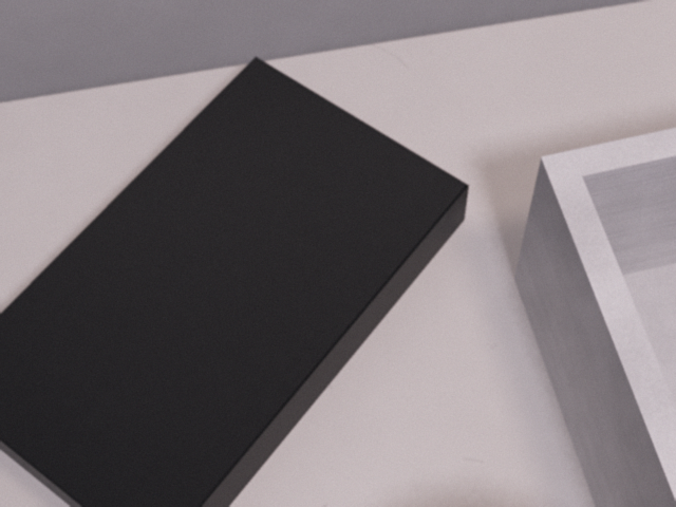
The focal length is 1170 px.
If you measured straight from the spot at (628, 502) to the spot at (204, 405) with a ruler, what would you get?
12.8 centimetres
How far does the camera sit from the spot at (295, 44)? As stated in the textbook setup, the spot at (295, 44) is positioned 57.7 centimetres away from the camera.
57.7 centimetres
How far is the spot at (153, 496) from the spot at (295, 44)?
29.2 centimetres
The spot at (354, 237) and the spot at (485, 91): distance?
9.5 centimetres
